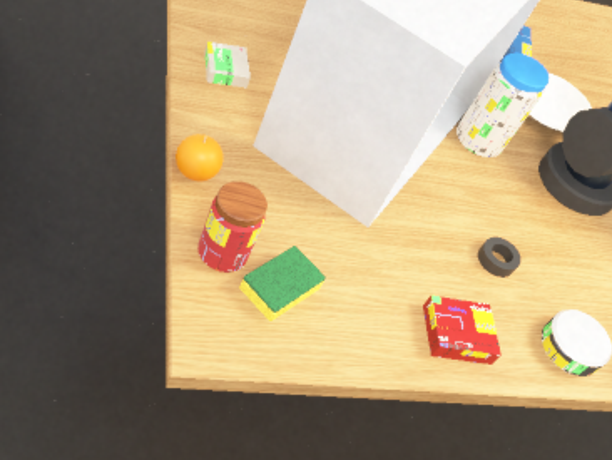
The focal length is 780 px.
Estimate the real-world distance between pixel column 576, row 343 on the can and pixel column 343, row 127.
40.6 cm
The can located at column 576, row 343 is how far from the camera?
101.8 cm
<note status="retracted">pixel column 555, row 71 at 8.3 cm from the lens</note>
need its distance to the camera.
147.8 cm
